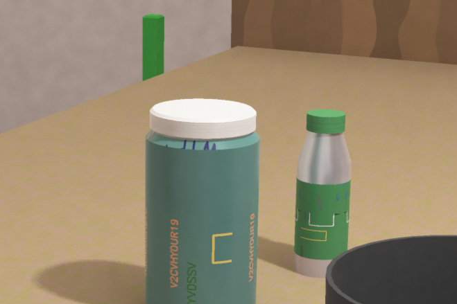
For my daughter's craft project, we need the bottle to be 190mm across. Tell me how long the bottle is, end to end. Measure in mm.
Approx. 132mm.
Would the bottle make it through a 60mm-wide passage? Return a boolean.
True
